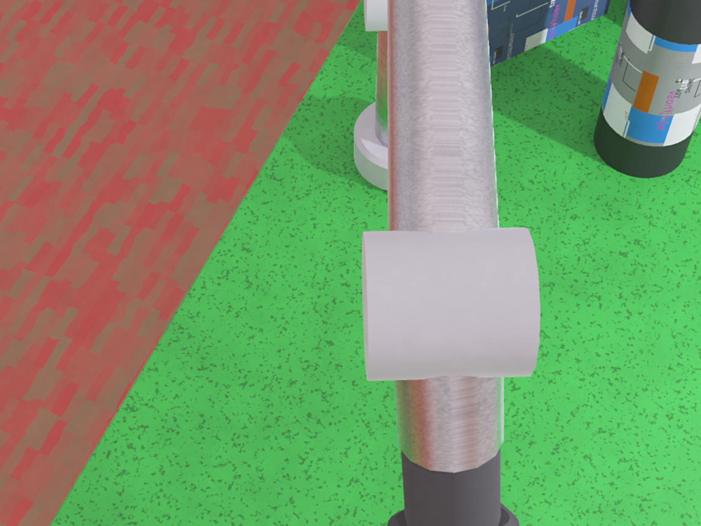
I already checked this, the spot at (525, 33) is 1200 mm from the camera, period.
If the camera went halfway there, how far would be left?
600 mm
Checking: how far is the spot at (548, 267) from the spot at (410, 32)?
496 mm
